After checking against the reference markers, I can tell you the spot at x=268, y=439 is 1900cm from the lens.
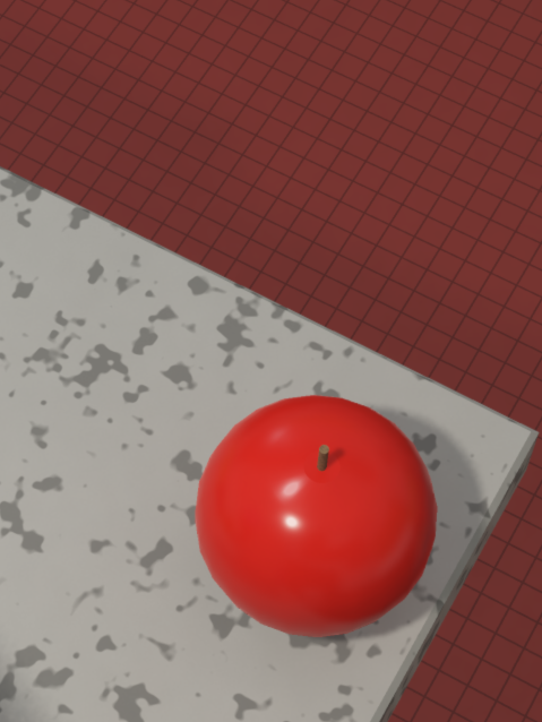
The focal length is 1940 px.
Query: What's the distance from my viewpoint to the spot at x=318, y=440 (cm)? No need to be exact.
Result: Its depth is about 50cm.
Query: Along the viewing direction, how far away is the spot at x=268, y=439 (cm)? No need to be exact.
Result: I think there's been a mix-up: it looks like 51cm, not 1900cm.
